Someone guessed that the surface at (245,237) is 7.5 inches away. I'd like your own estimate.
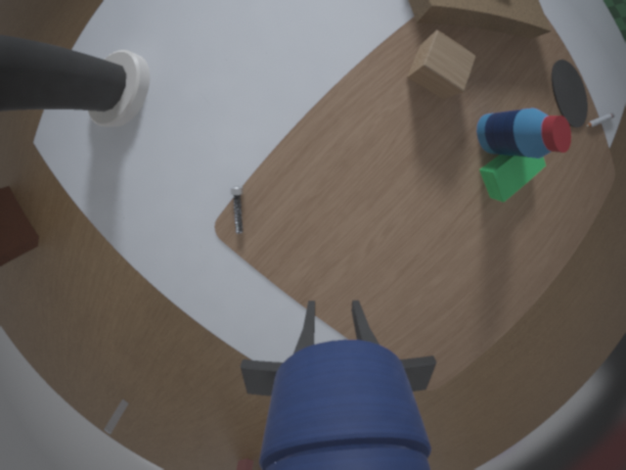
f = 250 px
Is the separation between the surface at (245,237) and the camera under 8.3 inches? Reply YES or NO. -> NO
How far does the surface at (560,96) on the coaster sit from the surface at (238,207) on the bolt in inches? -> Roughly 17.1 inches in a straight line.
